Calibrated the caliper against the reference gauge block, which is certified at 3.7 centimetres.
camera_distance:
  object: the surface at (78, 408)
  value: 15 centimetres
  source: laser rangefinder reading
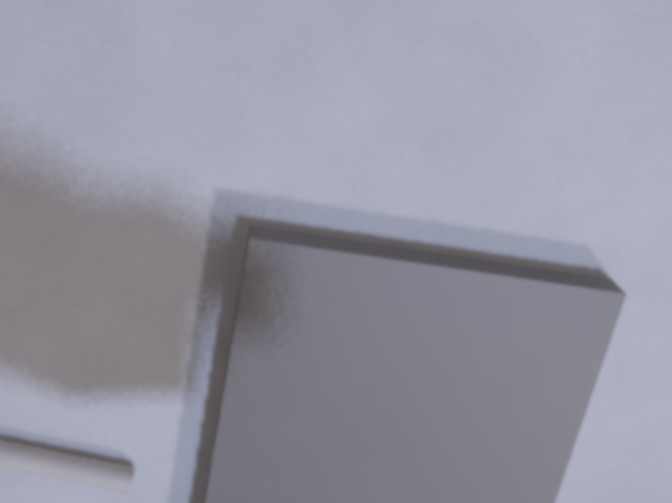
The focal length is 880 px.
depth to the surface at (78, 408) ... 15 centimetres.
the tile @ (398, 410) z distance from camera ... 14.9 centimetres.
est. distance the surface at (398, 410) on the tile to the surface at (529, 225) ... 3.8 centimetres.
